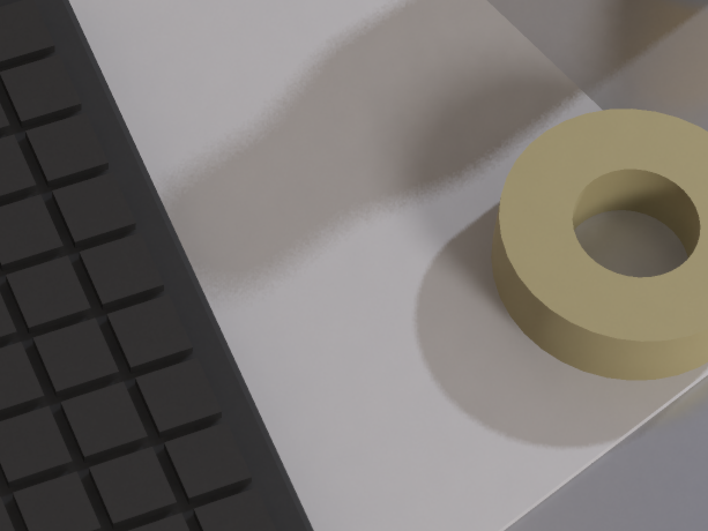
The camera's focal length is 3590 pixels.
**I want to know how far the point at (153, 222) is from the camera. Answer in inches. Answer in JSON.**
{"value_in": 34.9}

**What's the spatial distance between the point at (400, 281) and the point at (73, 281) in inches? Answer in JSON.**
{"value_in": 3.3}

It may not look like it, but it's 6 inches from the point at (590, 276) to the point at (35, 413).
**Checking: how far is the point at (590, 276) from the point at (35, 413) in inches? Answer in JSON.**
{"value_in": 6}

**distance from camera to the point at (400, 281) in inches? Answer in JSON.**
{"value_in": 38.3}

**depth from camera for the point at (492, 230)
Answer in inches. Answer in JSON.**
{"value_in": 38.7}

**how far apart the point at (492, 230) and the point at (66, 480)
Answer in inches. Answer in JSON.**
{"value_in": 5.8}

